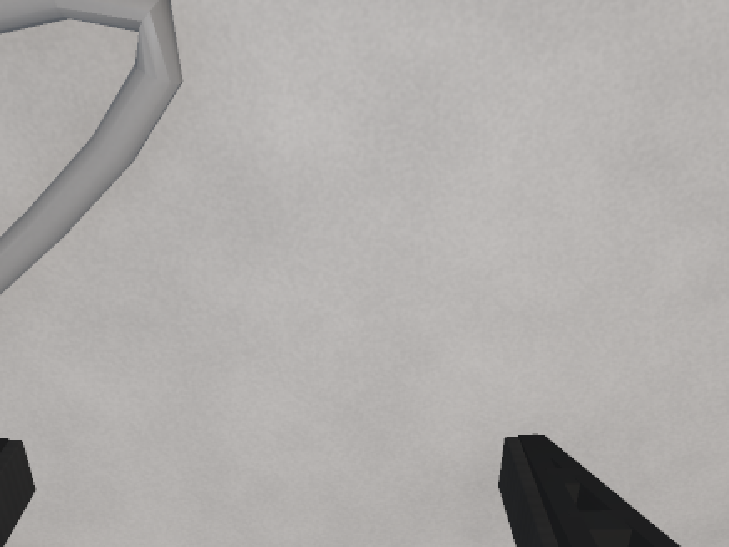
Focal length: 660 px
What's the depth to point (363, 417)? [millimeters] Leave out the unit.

115

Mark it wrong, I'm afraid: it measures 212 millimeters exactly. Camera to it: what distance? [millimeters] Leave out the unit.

212

